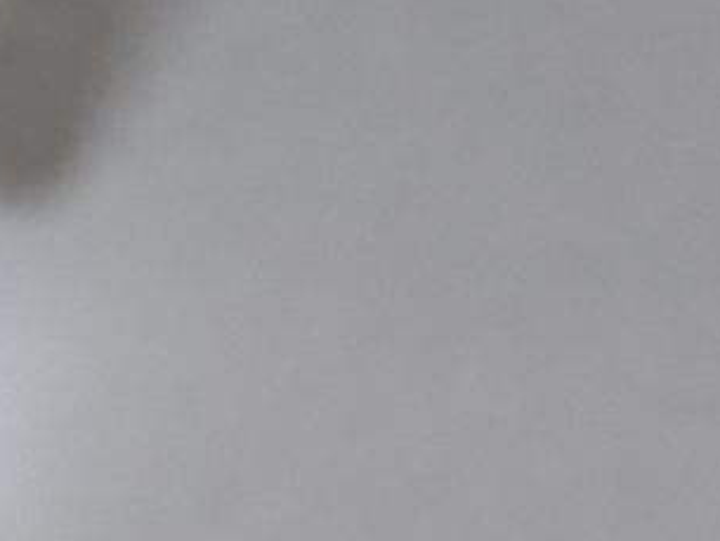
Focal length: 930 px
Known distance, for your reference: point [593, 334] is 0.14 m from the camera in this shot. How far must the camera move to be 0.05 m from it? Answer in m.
0.09 m
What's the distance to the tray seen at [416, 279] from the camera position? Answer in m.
0.135 m
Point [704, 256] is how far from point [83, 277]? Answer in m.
0.09 m
